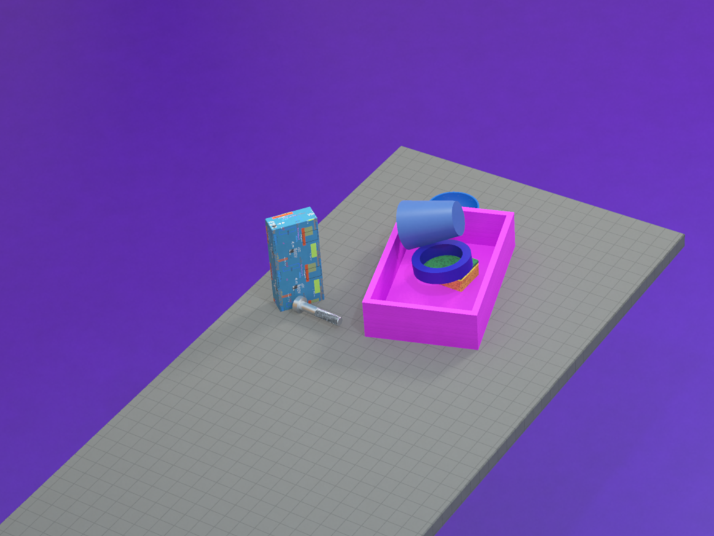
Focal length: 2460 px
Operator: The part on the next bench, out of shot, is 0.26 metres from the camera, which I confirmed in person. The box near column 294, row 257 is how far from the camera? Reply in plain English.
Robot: 4.24 metres or so.
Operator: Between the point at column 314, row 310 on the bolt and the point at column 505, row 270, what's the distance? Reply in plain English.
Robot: My estimate is 0.35 metres.
